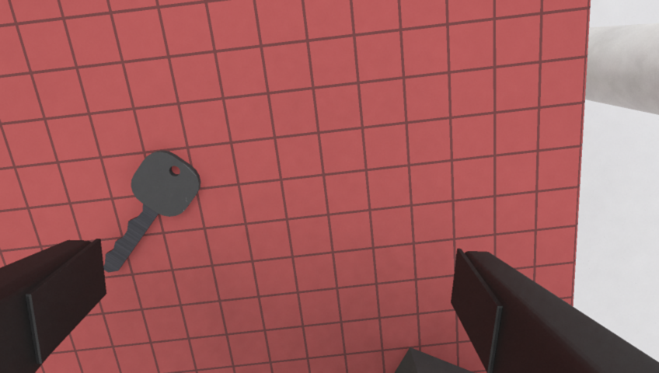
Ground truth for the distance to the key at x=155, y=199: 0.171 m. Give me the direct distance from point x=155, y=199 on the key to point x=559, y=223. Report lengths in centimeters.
About 15.7 centimeters.
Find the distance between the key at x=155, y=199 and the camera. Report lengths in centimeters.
17.1 centimeters.
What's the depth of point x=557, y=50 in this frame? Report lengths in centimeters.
About 16.1 centimeters.
